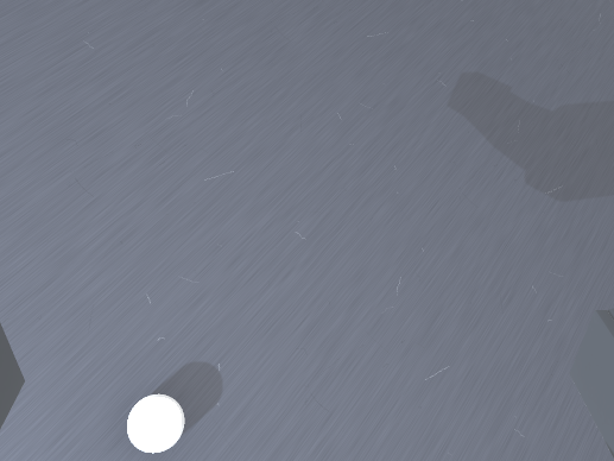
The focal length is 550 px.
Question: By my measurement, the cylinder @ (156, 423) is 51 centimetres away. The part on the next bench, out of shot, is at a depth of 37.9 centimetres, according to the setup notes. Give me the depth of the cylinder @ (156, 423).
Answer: 51 centimetres

